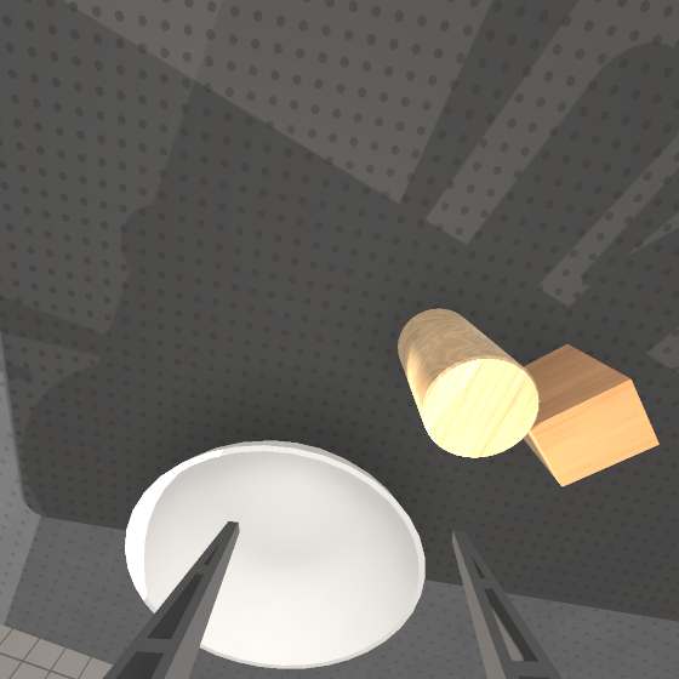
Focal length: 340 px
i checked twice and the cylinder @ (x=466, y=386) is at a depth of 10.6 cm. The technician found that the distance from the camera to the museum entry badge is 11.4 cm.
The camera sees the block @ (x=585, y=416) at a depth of 13.3 cm.
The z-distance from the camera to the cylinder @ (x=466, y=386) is 10.6 cm.
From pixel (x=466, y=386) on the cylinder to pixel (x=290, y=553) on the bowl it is 16.9 cm.
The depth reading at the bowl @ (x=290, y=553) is 20.8 cm.
